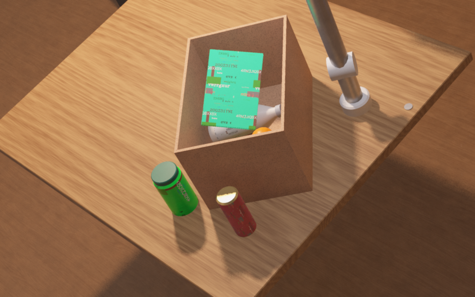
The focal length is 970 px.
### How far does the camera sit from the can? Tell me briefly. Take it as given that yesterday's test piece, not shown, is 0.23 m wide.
Roughly 2.18 m from the viewpoint.

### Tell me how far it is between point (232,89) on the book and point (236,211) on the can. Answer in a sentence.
My estimate is 0.31 m.

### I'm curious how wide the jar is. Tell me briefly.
About 0.07 m across.

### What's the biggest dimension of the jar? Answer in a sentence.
I'd say 0.14 m.

